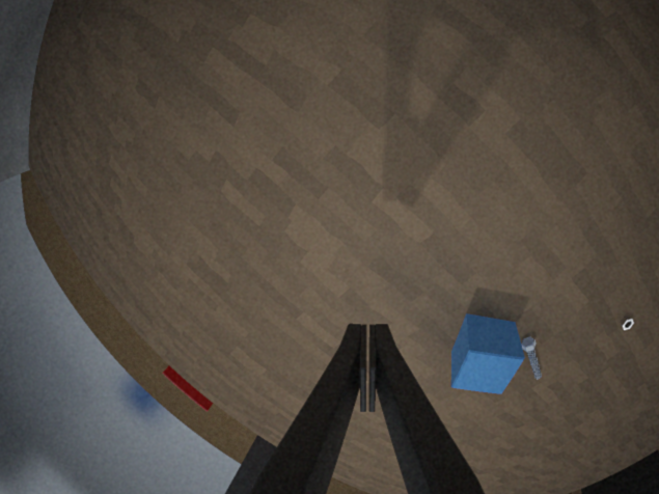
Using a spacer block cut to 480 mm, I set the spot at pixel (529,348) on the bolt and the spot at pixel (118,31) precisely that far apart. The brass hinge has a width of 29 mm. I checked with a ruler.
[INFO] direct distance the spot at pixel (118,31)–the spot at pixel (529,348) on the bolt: 480 mm
